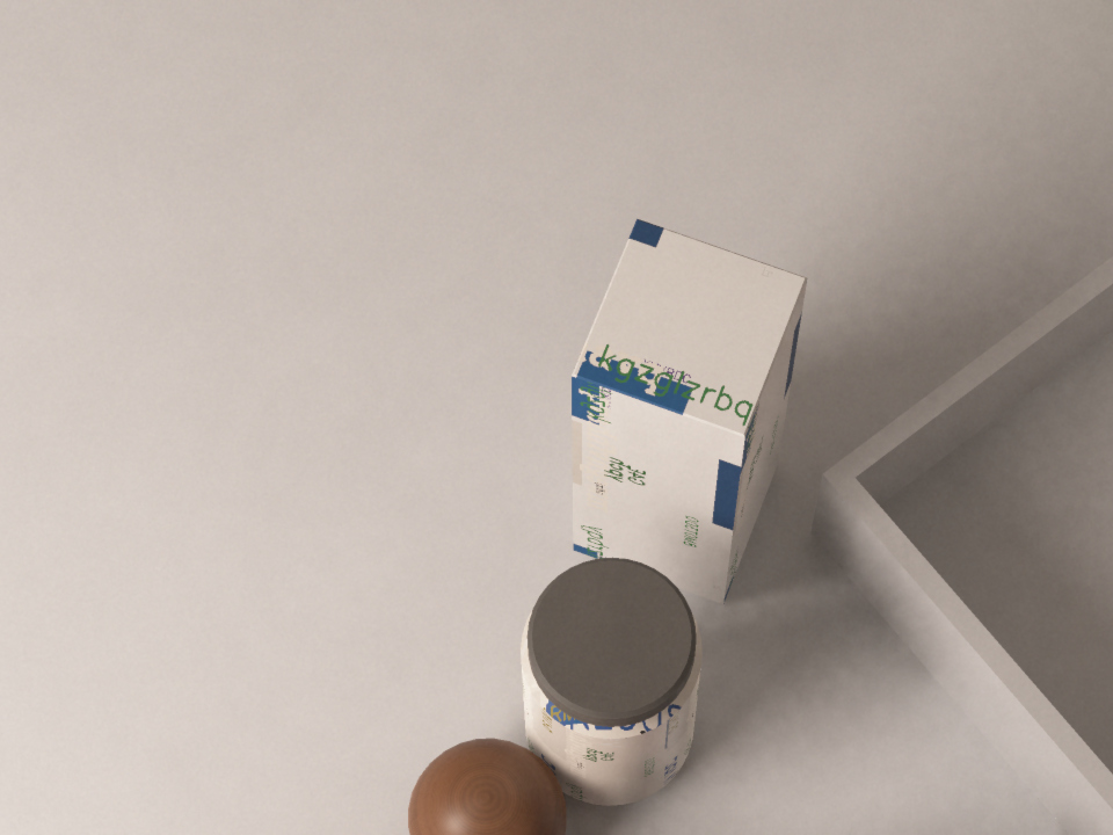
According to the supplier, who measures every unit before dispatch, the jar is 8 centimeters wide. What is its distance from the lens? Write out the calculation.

Physical span = 8.0 cm (as stated)
Endpoints: (523, 681), (698, 681)
Apparent span = 698 - 523 = 175 px
Focal length ≈ 3190 px
Distance from the camera = focal length * physical span / apparent span = 3190 * 8.0 / 175 = 145.8 cm
